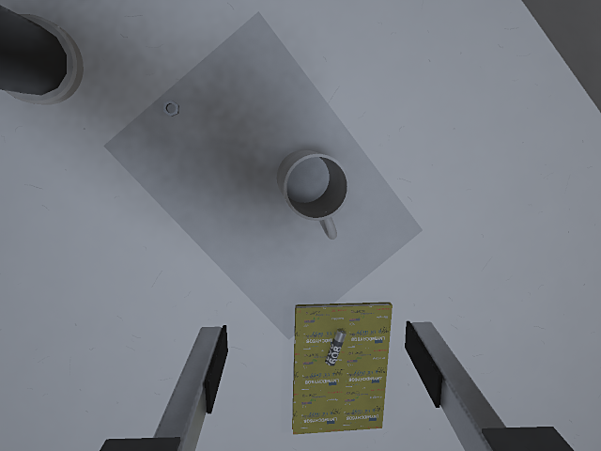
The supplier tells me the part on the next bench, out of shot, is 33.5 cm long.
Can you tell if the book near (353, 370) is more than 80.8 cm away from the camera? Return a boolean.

False

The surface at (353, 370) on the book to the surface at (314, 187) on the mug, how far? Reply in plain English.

The vector from the surface at (353, 370) on the book to the surface at (314, 187) on the mug has a length of 26.7 cm.

